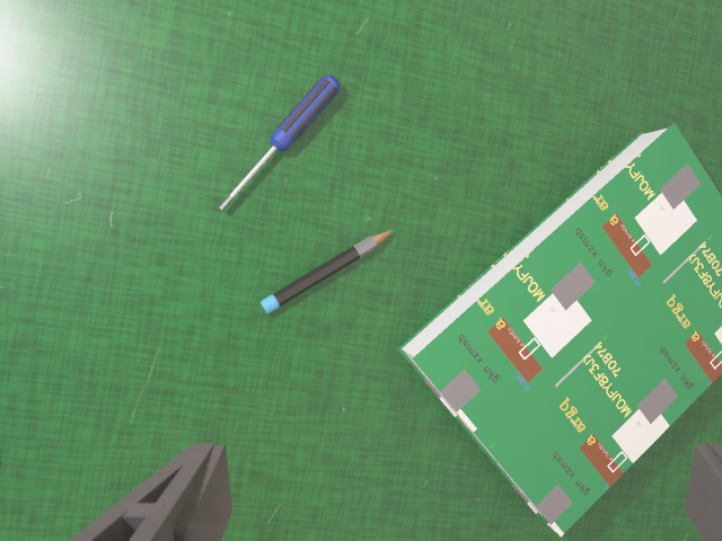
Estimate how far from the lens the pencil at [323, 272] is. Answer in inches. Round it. Relative to the camera, the pencil at [323, 272] sits at a depth of 16 inches.
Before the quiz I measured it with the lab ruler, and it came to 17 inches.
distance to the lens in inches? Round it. The distance from the camera to the pencil at [323, 272] is 17 inches.
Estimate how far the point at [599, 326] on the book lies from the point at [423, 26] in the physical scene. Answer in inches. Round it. The segment joining the point at [599, 326] on the book and the point at [423, 26] has a length of 10 inches.
